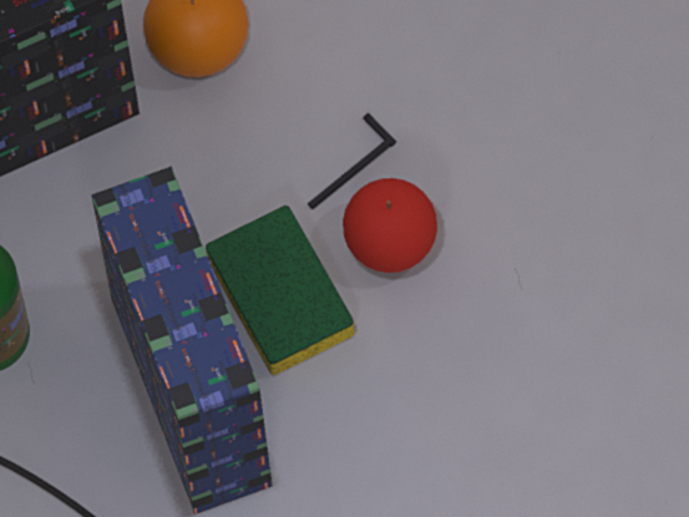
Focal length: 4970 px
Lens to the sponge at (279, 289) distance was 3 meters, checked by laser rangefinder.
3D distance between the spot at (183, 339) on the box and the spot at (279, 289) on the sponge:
0.17 meters
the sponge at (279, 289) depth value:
3 meters
